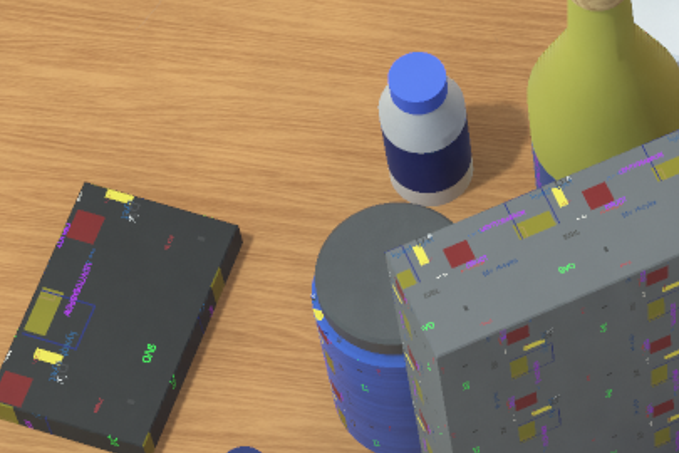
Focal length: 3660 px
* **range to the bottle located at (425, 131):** 1.89 m.
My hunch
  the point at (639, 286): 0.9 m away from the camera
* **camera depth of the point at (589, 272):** 1.61 m.
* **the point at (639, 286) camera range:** 1.62 m.
